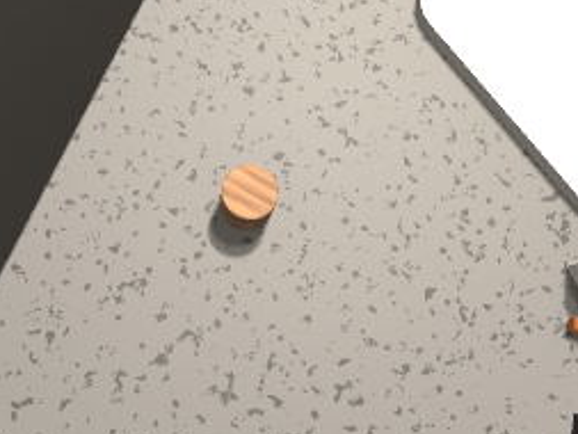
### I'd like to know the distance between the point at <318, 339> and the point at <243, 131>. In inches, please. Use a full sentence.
A string stretched from the point at <318, 339> to the point at <243, 131> would measure 5.7 inches.

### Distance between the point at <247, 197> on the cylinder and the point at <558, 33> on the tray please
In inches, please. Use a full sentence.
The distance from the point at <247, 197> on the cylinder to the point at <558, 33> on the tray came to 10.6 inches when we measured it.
In the real scene, the point at <247, 197> on the cylinder and the point at <558, 33> on the tray are separated by 10.6 inches, point to point.

